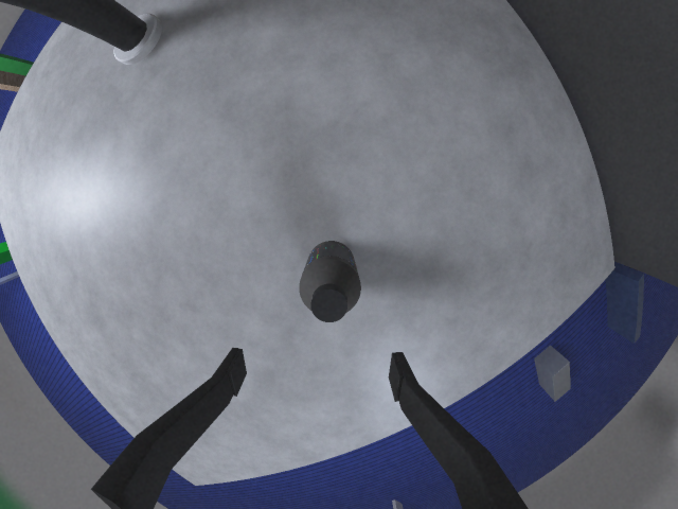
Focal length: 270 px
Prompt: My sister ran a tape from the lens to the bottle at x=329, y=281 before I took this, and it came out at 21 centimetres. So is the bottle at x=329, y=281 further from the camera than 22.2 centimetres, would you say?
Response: no

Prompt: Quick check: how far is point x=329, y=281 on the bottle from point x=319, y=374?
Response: roughly 20.2 centimetres

